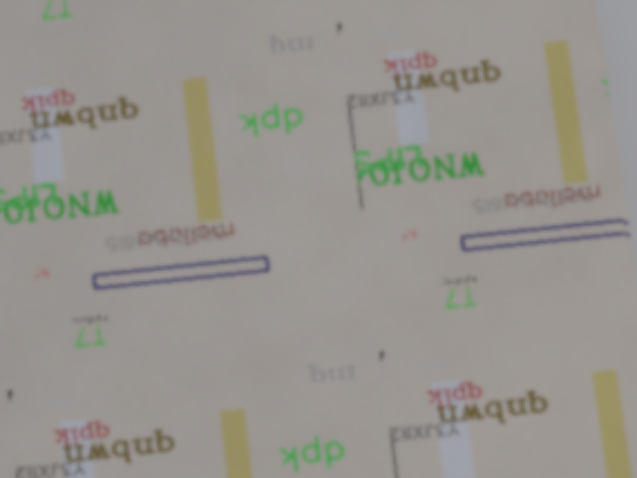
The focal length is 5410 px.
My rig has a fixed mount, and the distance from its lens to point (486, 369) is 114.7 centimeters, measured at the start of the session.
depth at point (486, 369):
114.7 centimeters
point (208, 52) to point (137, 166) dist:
3.2 centimeters
